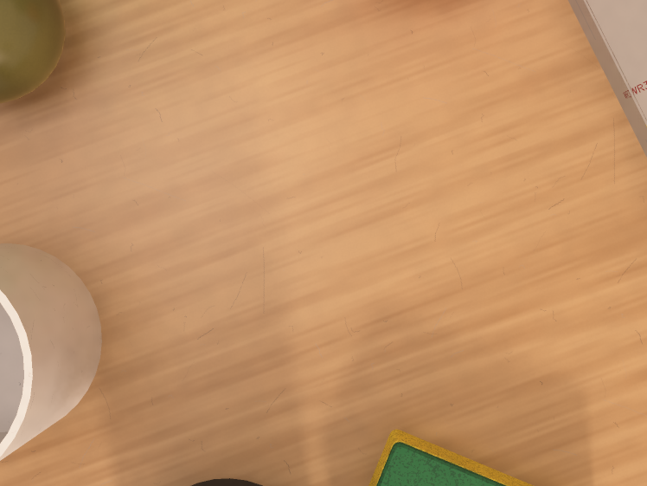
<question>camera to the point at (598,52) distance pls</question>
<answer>In camera coordinates, the point at (598,52) has a depth of 45.1cm.</answer>
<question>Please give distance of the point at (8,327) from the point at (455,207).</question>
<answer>The point at (8,327) and the point at (455,207) are 21.3cm apart.</answer>
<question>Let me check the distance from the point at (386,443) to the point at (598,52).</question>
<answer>The Euclidean distance from the point at (386,443) to the point at (598,52) measures 20.3cm.</answer>
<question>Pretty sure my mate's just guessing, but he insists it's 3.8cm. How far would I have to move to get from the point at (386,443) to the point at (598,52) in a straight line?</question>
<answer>In the real scene, the point at (386,443) and the point at (598,52) are separated by 20.3cm, point to point.</answer>
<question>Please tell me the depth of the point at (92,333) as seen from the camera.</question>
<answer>The camera sees the point at (92,333) at a depth of 45.2cm.</answer>
